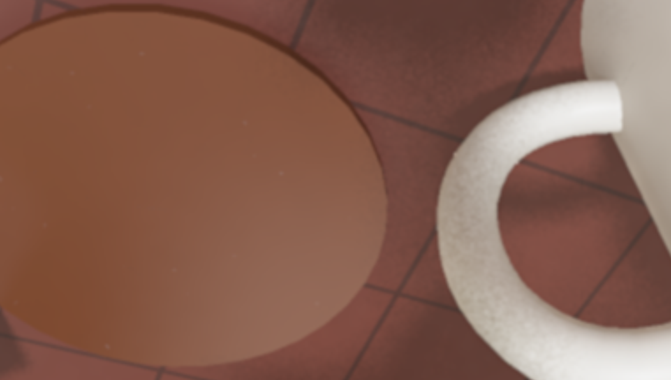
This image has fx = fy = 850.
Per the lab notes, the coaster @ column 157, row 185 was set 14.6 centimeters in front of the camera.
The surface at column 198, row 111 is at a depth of 13.7 centimeters.
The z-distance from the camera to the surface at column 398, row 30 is 13.2 centimeters.
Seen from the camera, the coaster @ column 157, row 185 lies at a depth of 14.6 centimeters.
